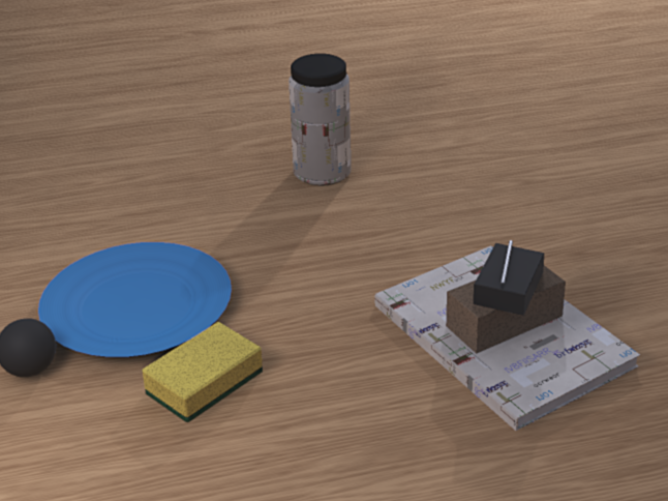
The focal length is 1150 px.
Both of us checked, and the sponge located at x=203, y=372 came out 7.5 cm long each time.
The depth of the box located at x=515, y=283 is 80.7 cm.
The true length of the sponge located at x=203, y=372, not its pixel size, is 7.5 cm.
